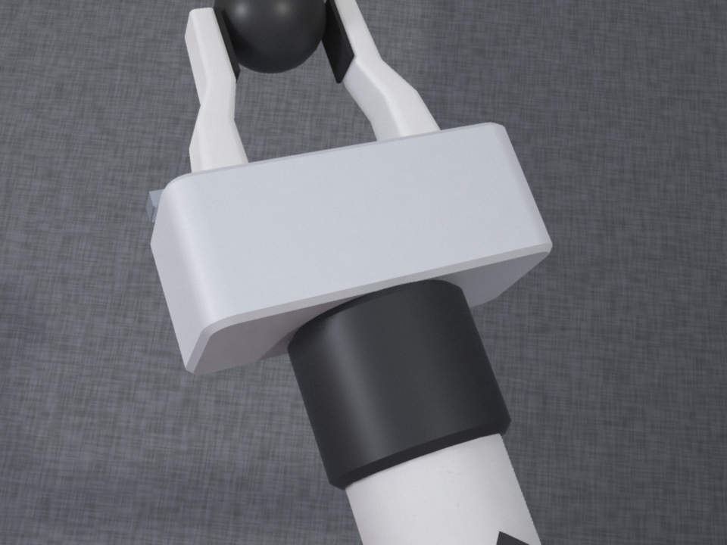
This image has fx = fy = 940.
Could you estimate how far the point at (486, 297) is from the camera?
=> About 35 centimeters.
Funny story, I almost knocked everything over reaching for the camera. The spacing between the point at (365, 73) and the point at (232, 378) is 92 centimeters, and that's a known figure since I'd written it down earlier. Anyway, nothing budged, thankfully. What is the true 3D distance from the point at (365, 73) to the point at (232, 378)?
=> It comes to 92 centimeters.
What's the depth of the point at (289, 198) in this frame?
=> It's 29 centimeters away.
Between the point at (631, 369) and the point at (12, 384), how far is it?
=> It comes to 80 centimeters.
